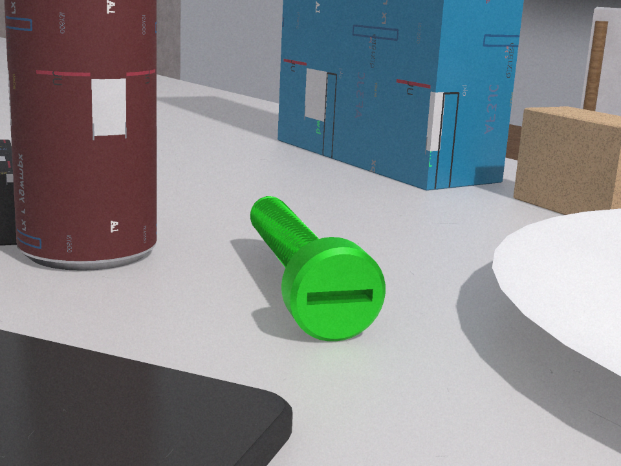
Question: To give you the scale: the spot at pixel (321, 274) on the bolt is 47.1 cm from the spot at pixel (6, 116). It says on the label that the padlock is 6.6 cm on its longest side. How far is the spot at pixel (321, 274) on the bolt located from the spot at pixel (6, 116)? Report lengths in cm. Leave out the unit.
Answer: 47.1

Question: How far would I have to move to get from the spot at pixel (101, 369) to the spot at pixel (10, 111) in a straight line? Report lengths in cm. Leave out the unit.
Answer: 13.2

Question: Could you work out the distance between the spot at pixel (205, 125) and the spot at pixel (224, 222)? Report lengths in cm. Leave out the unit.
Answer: 27.8

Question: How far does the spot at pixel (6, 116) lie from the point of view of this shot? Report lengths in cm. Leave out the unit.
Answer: 64

